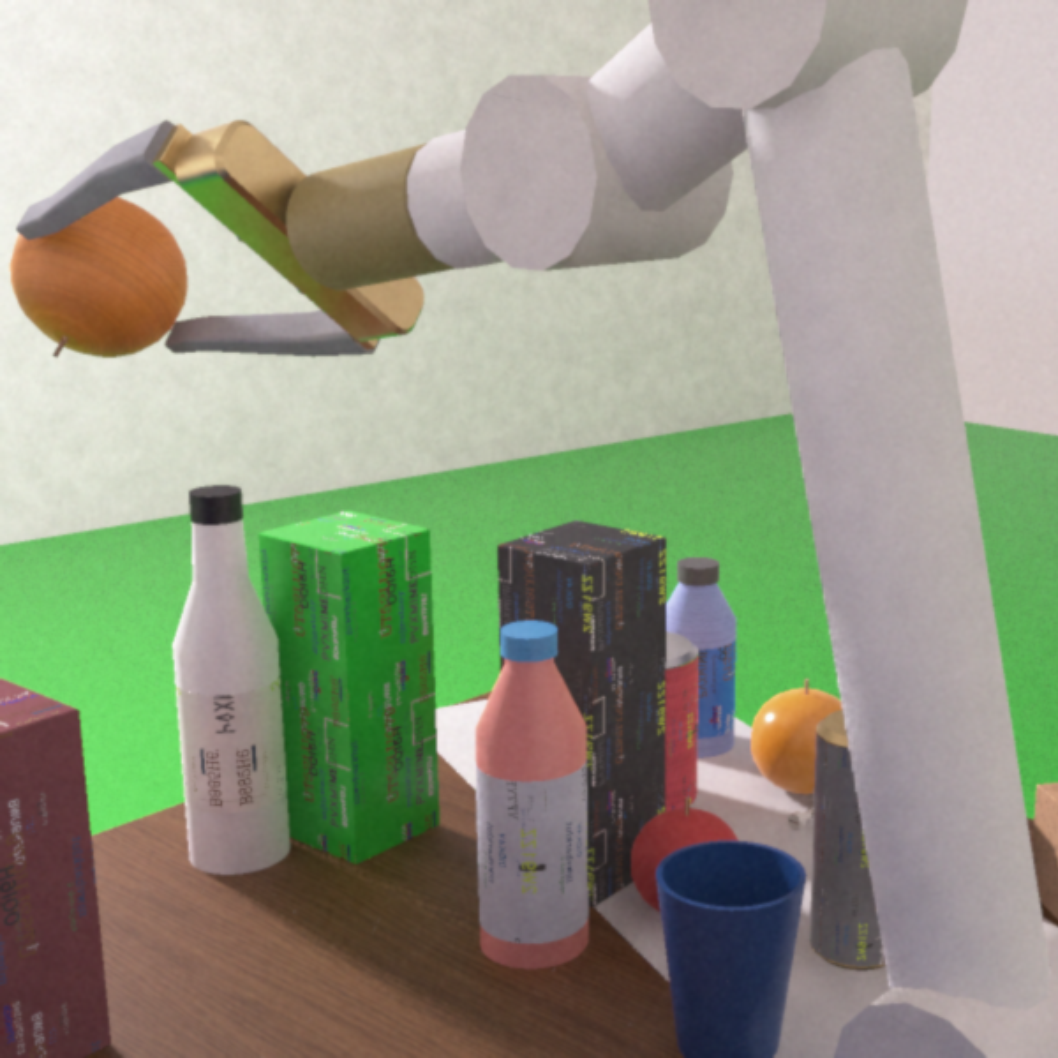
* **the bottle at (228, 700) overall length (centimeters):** 23.6
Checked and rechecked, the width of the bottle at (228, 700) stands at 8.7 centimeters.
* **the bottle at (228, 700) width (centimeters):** 8.7
